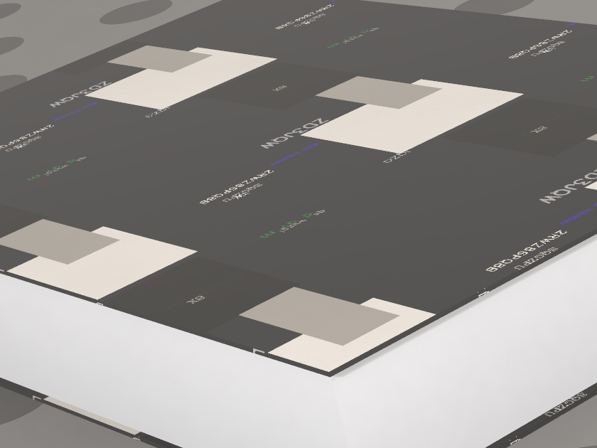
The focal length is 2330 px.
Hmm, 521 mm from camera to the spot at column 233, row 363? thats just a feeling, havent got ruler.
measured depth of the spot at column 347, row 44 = 570 mm
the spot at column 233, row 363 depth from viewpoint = 414 mm
